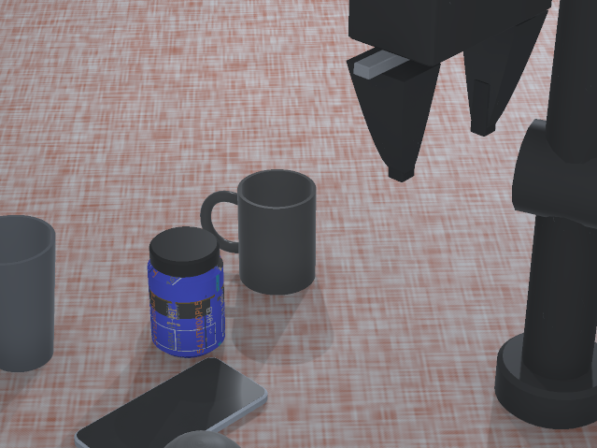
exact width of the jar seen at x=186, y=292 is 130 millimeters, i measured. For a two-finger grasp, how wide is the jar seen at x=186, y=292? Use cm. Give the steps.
Real size ≈ 13.0 cm (from the question)
So the width is 13.0 cm.
